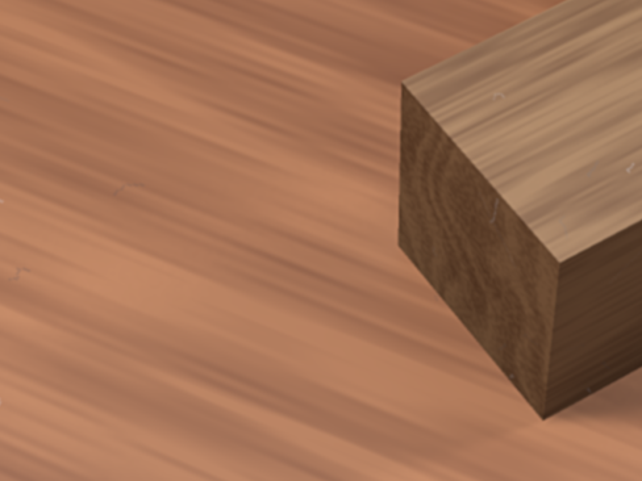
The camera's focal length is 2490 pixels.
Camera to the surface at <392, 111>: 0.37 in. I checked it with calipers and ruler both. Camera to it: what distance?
Roughly 16.1 in. The 0.37 in figure must have the wrong number or unit.
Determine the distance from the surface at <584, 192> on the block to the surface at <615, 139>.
Looks like 0.4 in.
